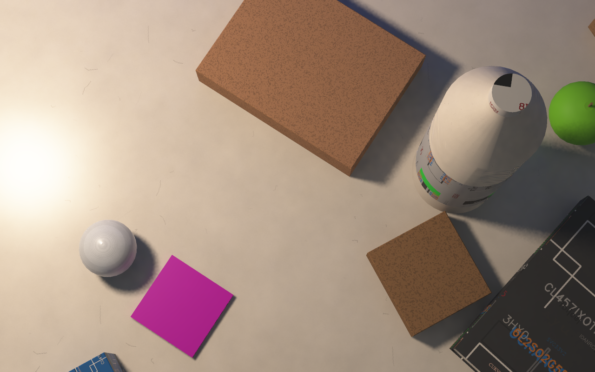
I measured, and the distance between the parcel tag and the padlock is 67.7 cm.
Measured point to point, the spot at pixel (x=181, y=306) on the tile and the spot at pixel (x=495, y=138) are 39.4 cm apart.
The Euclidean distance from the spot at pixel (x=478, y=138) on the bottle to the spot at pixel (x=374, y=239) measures 27.2 cm.
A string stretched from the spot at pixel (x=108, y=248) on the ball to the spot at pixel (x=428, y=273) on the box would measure 31.5 cm.
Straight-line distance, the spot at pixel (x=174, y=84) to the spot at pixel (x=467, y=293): 37.1 cm.
